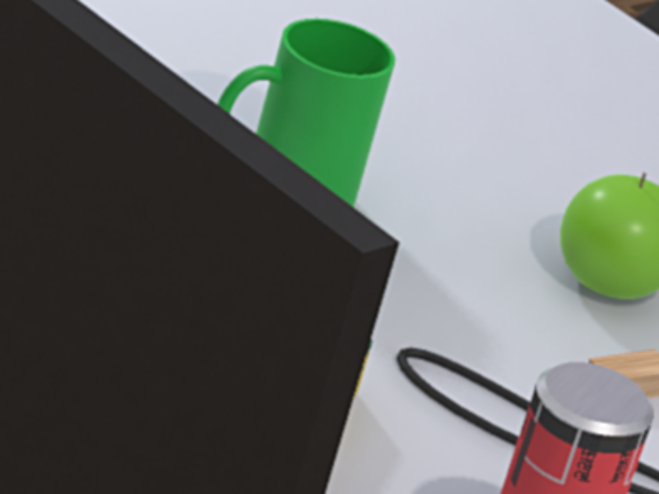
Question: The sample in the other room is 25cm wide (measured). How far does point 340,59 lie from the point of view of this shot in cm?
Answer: Roughly 220cm.

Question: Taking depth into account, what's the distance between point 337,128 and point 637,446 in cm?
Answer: Just about 38cm.

